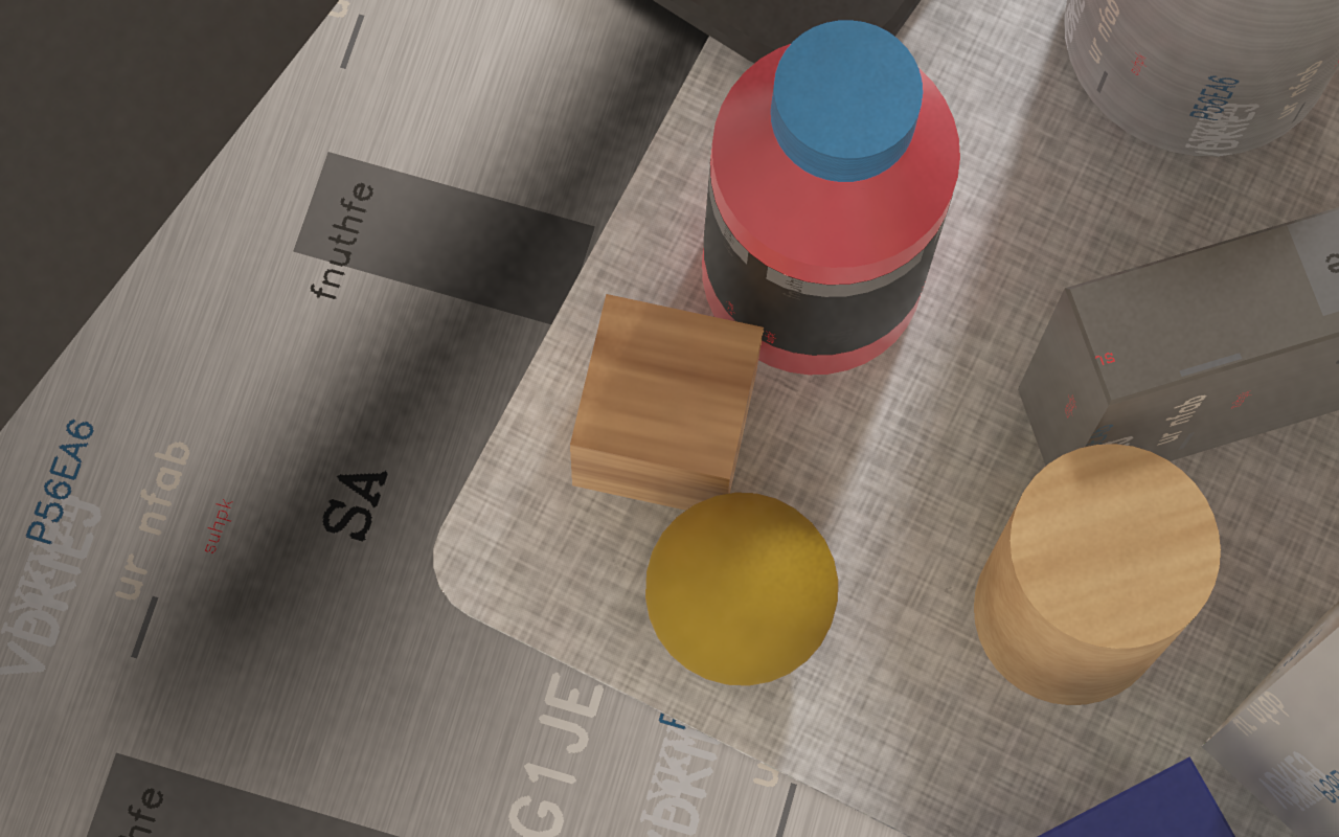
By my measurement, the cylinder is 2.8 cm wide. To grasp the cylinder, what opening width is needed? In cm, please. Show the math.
Real span ≈ 2.8 cm (your figure)
So the width is 2.8 cm.
